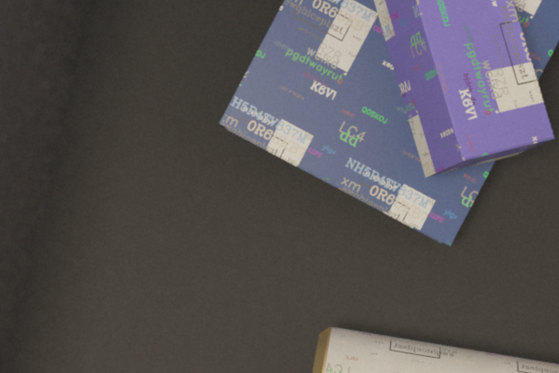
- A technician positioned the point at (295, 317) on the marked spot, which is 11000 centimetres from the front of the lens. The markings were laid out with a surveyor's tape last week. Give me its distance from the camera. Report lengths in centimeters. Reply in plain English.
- Roughly 65.2 centimetres. The 11000 centimetres figure must have the wrong number or unit.
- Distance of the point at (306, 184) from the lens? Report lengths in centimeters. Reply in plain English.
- Approximately 67.2 centimetres.
